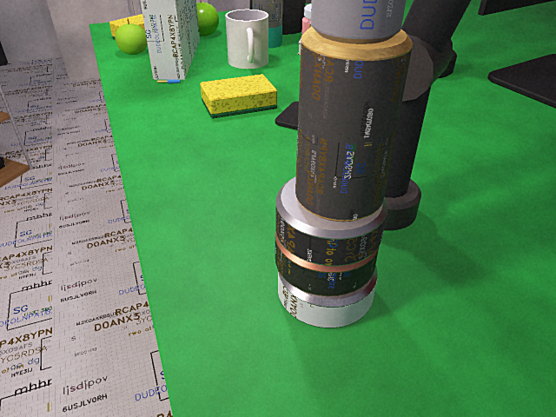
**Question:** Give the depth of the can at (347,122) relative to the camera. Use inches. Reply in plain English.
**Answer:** Roughly 10.6 in from the viewpoint.

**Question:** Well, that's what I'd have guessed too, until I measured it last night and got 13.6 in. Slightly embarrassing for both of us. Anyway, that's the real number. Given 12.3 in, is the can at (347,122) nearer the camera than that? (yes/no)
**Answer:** No.

